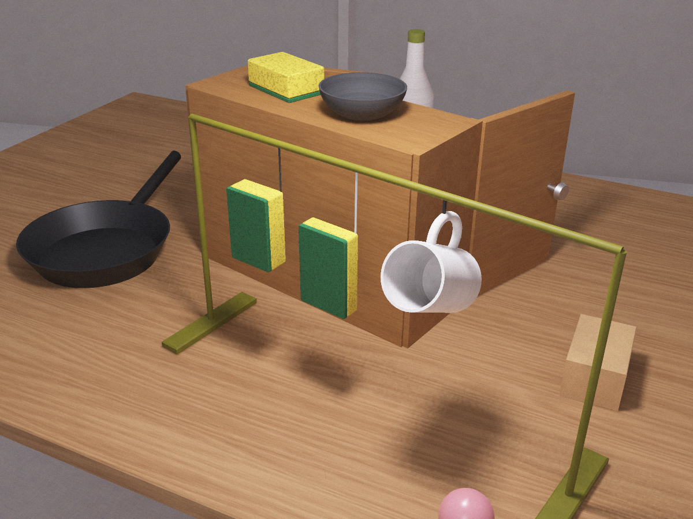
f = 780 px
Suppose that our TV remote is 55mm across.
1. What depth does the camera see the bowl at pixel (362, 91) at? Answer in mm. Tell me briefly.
Roughly 1093mm from the viewpoint.
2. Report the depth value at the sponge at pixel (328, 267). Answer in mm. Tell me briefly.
It's roughly 896mm from the lens.
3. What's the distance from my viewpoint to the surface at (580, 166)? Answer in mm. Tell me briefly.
Depth: 3391mm.
